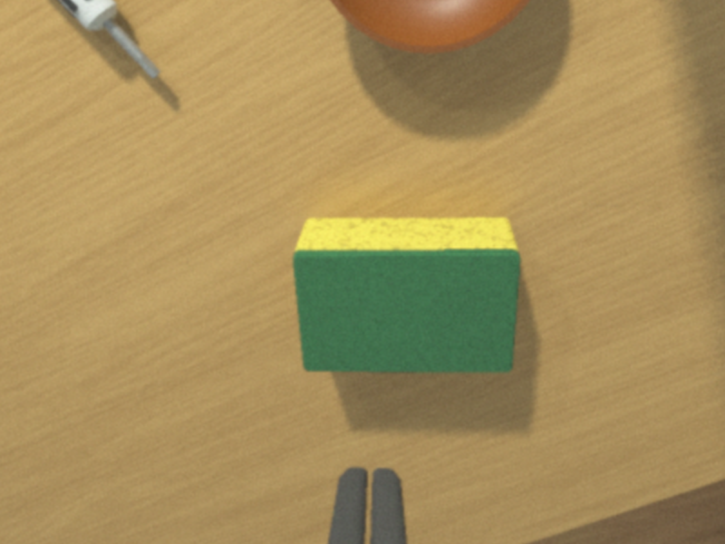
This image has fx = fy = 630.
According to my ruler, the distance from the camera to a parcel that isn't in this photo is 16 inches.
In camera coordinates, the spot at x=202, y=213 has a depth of 13 inches.
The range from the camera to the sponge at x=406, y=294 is 12 inches.
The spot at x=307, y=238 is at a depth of 12 inches.
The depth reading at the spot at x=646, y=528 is 61 inches.
